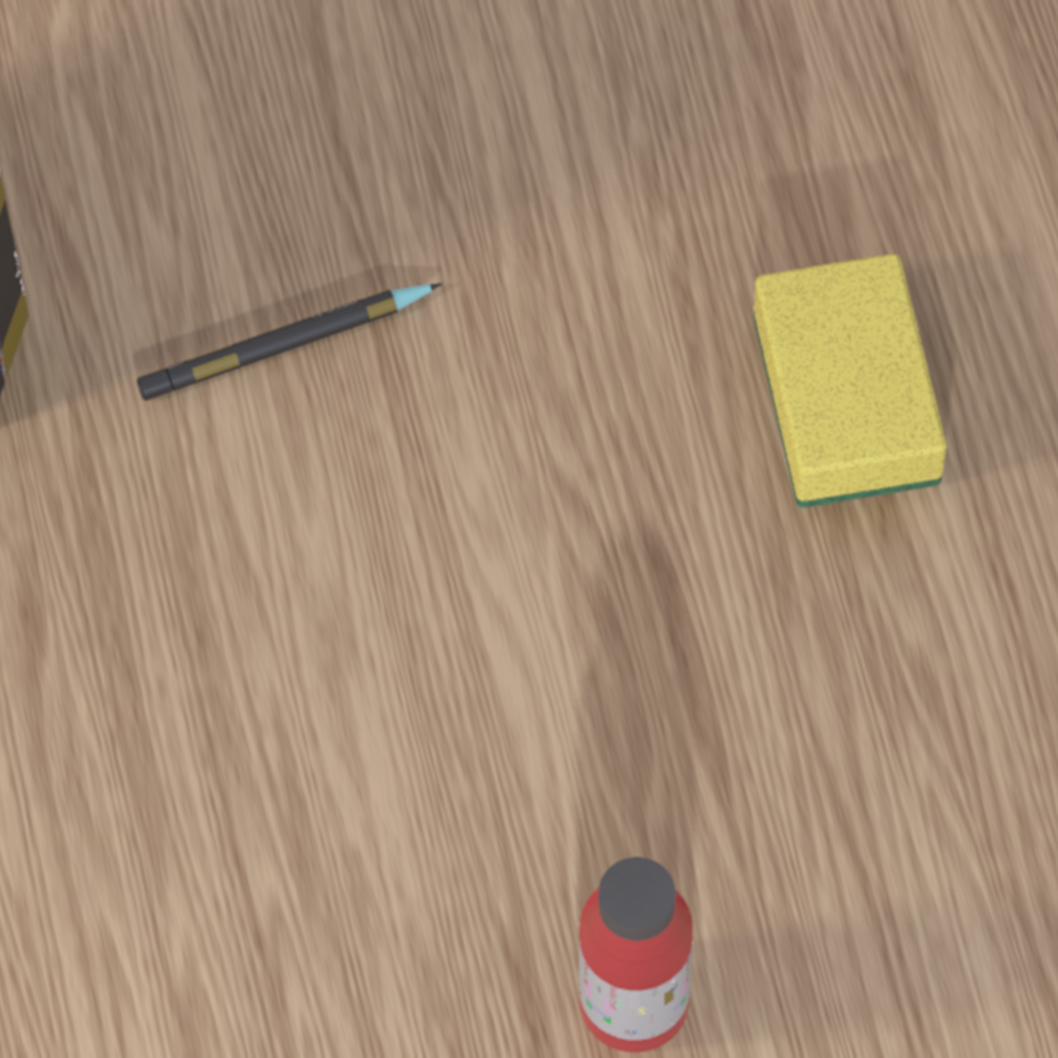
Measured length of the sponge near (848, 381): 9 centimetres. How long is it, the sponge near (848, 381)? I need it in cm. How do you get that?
Physical span ≈ 9.0 cm, as given
No estimate is needed, so the answer is 9.0 cm.
